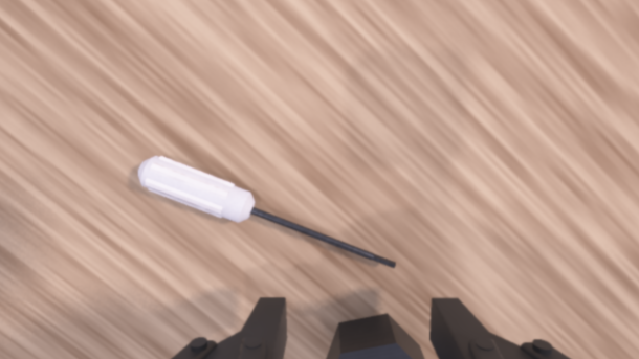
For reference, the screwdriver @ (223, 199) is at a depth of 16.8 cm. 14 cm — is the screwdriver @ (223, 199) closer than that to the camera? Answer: no
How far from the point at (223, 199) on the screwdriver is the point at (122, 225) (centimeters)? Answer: 6.7
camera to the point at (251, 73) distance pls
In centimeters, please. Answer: 17.2
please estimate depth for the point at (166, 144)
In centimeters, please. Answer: 18
